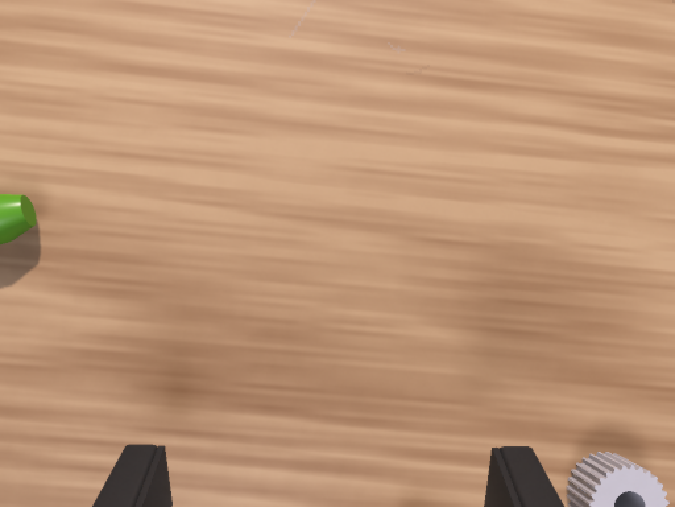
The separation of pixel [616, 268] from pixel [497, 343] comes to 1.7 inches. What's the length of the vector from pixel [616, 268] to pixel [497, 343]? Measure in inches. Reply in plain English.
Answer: It's 1.7 inches, as stated.
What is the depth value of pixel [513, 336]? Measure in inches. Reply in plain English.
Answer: Depth: 6.7 inches.
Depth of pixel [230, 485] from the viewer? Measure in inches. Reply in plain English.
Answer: The camera is 6.3 inches from pixel [230, 485].
